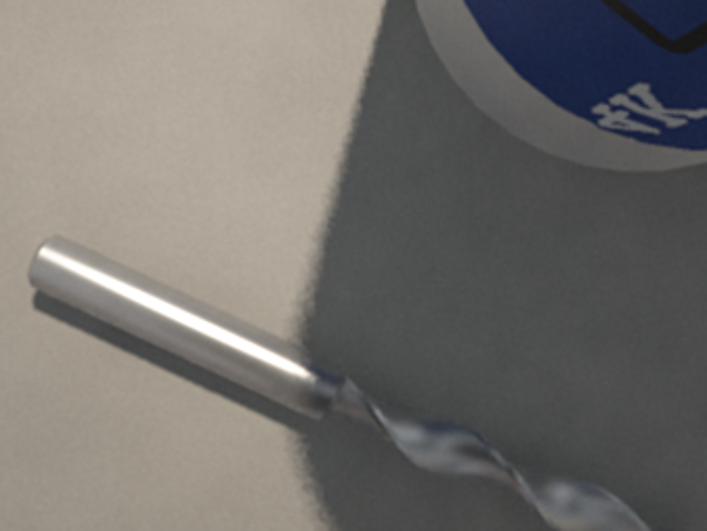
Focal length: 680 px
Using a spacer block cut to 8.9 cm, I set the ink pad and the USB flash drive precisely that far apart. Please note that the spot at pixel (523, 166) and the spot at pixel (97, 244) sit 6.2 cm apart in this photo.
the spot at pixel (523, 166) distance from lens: 10.2 cm.
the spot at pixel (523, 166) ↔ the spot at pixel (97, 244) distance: 6.2 cm.
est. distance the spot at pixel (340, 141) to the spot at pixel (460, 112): 1.8 cm.
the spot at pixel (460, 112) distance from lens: 10.1 cm.
